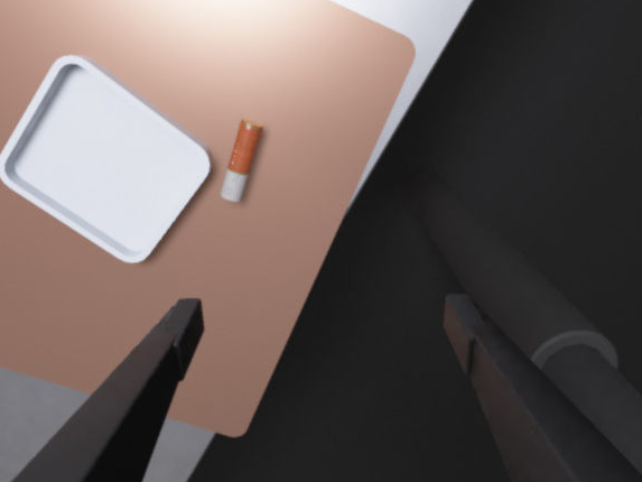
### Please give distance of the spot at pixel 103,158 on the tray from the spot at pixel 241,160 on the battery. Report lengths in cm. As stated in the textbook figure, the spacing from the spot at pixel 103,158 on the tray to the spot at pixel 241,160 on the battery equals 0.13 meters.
13

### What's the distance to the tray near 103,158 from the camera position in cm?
45.6

